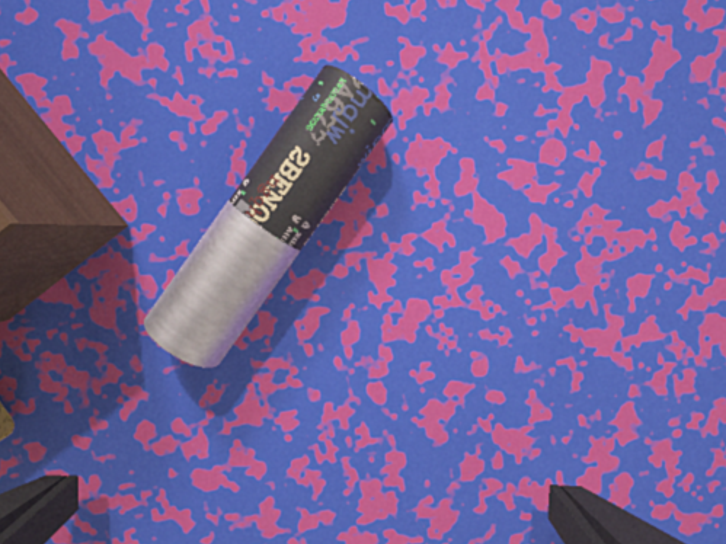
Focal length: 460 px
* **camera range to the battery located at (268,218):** 8.9 cm.
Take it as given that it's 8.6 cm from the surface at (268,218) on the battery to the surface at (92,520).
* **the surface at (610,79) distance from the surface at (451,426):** 8.9 cm.
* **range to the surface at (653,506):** 11.5 cm.
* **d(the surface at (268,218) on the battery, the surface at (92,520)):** 8.6 cm.
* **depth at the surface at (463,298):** 10.9 cm.
